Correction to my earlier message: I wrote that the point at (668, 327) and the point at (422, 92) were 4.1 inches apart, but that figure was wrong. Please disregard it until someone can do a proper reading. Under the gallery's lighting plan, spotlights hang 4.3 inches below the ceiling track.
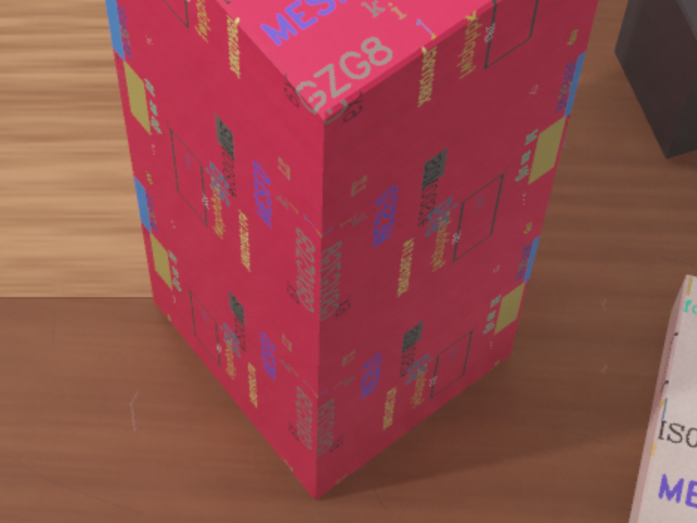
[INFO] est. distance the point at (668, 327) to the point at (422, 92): 7.9 inches
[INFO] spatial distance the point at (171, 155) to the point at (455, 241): 2.5 inches
